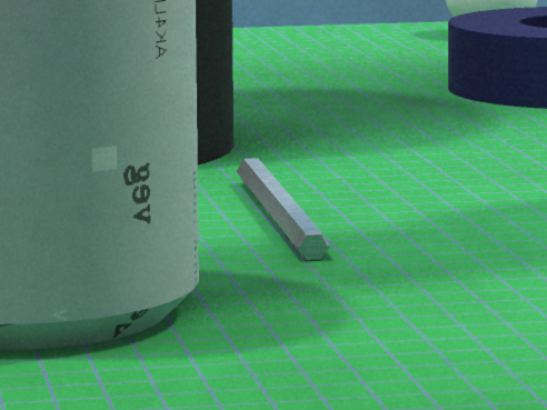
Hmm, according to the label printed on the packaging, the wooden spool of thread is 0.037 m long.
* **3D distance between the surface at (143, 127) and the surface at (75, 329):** 0.036 m.
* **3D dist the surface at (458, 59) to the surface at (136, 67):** 0.283 m.
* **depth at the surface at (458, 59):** 0.698 m.
